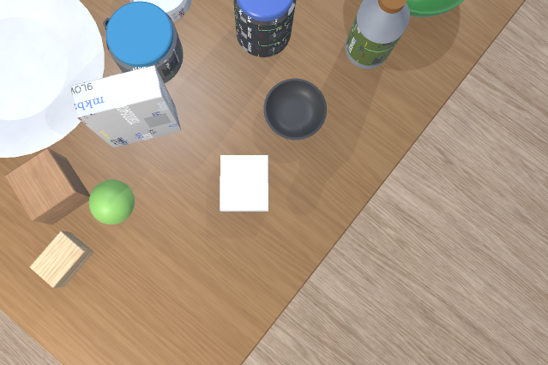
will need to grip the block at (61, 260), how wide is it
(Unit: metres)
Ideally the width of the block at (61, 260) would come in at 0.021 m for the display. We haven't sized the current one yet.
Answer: approximately 0.063 m
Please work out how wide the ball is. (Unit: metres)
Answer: approximately 0.054 m
